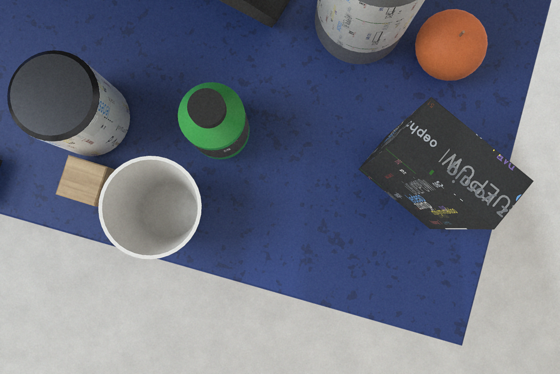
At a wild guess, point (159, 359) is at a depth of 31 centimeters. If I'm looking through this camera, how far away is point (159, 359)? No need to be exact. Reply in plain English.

Estimated at 134 centimeters.

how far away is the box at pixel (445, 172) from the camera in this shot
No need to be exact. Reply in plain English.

It's 42 centimeters away.

